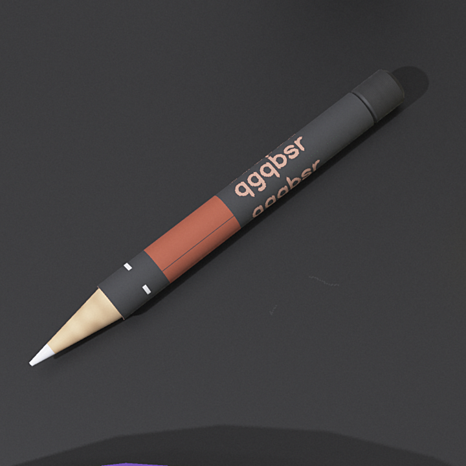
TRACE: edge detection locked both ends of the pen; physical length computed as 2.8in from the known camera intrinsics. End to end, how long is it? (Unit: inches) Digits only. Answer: 2.8
